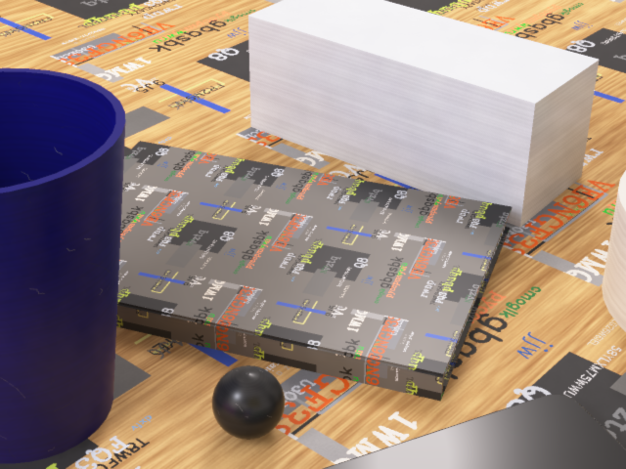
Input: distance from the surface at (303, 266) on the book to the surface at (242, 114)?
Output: Approximately 17.4 cm
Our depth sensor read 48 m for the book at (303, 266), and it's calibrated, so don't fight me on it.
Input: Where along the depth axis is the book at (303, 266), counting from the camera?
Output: 48 m can't be right. It looks like about 48 cm.
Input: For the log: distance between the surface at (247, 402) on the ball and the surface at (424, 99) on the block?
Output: Approximately 20.2 cm
